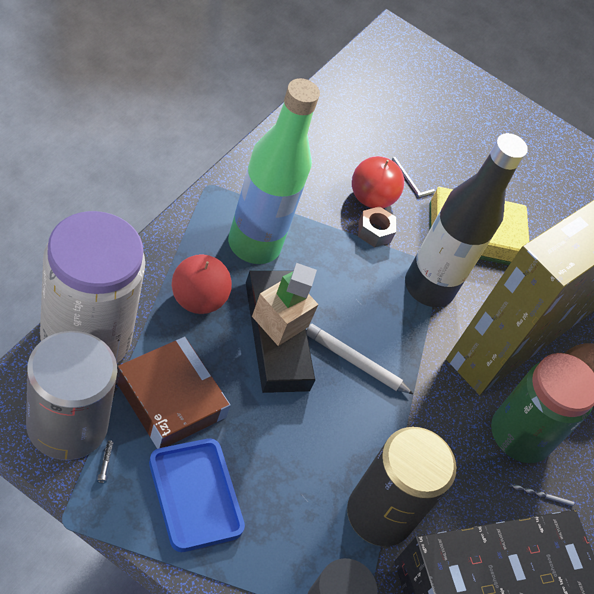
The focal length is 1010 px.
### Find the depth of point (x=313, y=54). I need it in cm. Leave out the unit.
225.2

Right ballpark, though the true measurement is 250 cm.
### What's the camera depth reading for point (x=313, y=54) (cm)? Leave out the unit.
250

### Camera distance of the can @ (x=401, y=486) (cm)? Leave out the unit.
93.6

